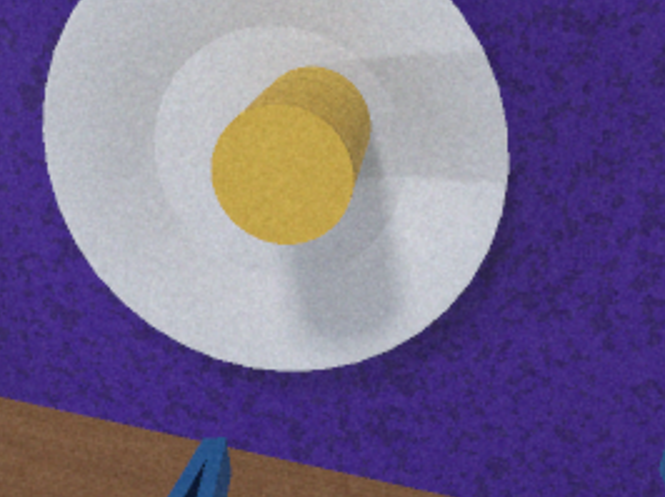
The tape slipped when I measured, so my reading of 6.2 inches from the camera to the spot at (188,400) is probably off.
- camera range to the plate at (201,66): 12.9 inches
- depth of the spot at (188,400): 15.7 inches
